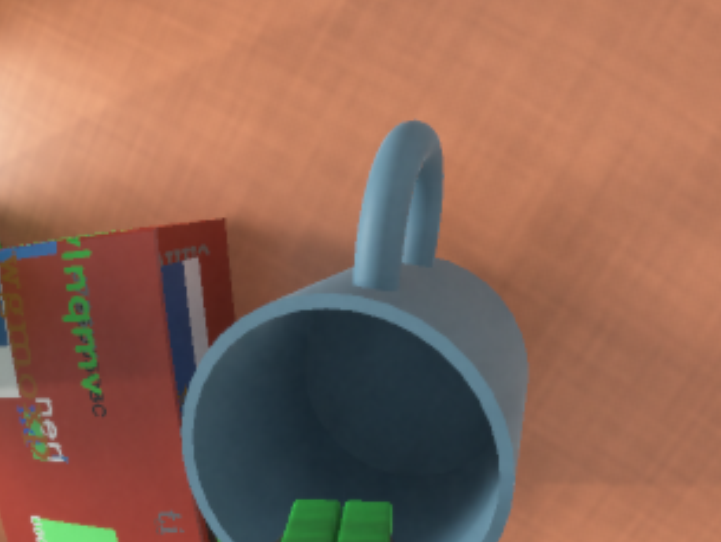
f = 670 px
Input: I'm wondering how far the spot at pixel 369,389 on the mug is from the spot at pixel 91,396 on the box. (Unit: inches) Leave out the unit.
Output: 3
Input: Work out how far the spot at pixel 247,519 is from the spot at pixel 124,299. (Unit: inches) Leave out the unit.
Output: 3
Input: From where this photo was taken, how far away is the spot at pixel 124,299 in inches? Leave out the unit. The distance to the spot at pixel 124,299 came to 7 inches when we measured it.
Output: 7
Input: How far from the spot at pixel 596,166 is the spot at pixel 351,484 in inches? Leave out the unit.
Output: 5
